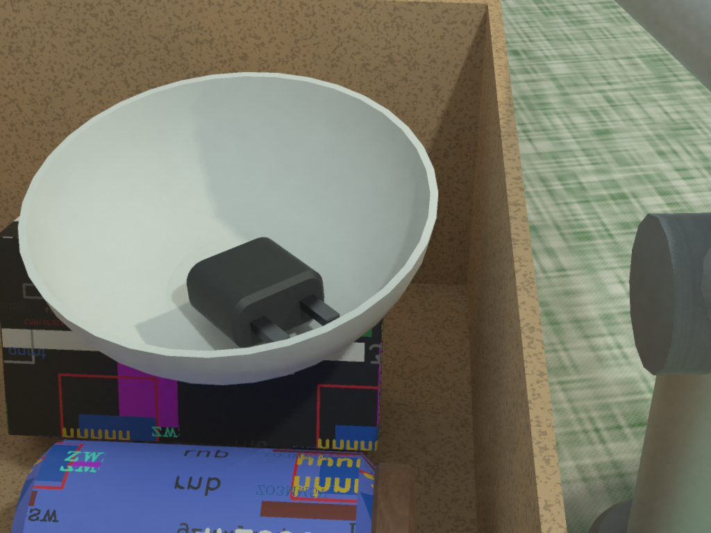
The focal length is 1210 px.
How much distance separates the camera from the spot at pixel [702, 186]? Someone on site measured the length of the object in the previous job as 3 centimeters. ~78.5 centimeters
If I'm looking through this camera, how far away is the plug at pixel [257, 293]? ~45 centimeters
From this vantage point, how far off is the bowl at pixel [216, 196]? ~52.5 centimeters
